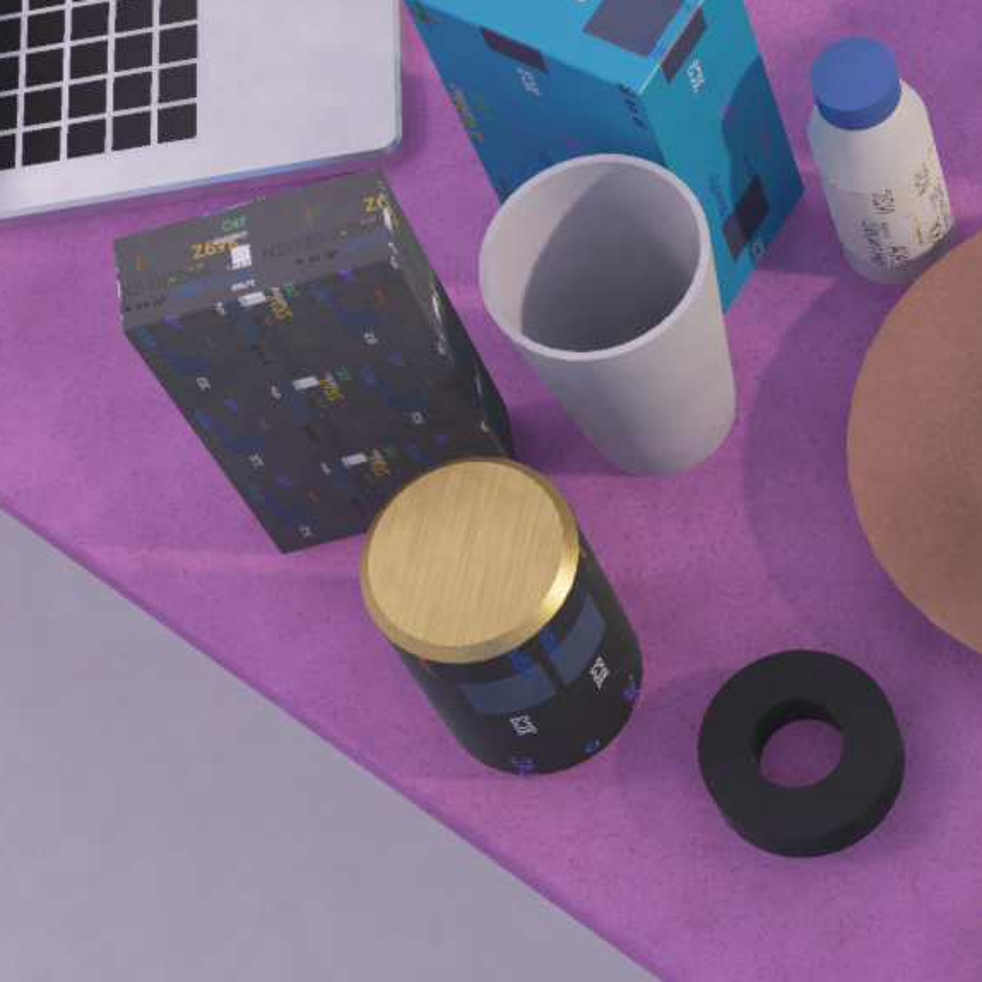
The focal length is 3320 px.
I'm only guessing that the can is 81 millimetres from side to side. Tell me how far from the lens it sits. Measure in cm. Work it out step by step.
Actual span ≈ 7.1 cm
Opposite edges: (413, 677), (594, 556)
Span in pixels = √((594 - 413)² + (677 - 556)²) = 218 px
Depth = focal length × actual span / span in pixels = 3320 × 7.1 / 218 = 108.1 cm
